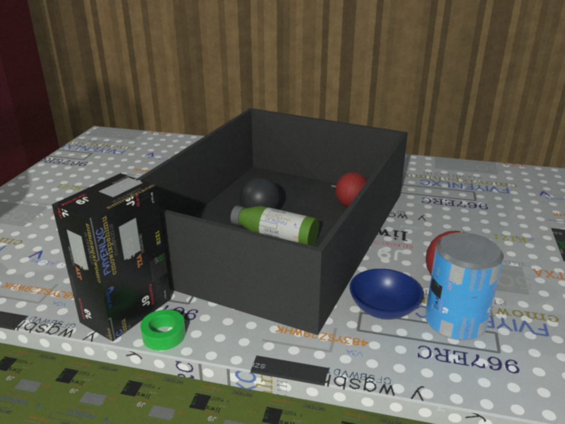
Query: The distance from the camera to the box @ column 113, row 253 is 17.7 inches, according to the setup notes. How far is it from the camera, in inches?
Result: 17.7 inches
